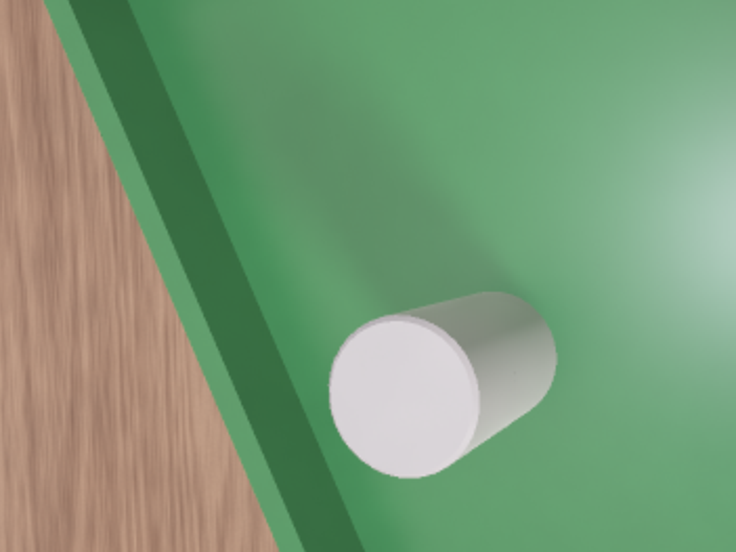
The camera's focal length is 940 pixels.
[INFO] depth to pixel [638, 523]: 21.7 centimeters.
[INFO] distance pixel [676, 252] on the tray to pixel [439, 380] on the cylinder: 6.9 centimeters.
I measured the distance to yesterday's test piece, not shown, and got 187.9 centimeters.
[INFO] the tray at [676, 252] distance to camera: 20.8 centimeters.
